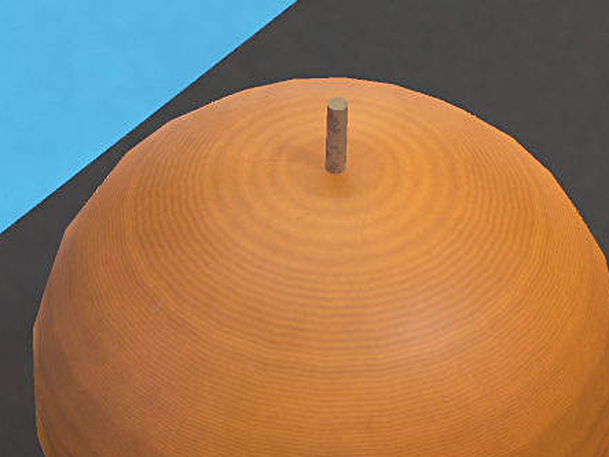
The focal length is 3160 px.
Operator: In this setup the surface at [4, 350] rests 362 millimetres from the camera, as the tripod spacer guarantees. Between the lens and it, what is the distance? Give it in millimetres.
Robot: 362 millimetres
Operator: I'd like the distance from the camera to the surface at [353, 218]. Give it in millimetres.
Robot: Approx. 298 millimetres
